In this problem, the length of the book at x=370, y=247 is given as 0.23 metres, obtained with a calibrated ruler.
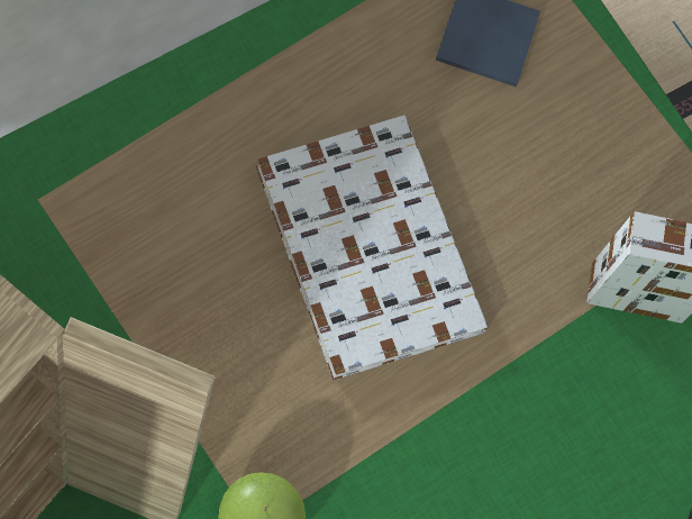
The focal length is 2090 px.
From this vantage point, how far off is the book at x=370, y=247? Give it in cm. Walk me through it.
Physical span ~ 23.0 cm (as stated)
Edges: (332, 137), (411, 355)
Span in pixels = sqrt((411 - 332)**2 + (355 - 137)**2) = 232 px
Distance from the camera = focal length * physical span / span in pixels = 2090 * 23.0 / 232 = 207.2 cm
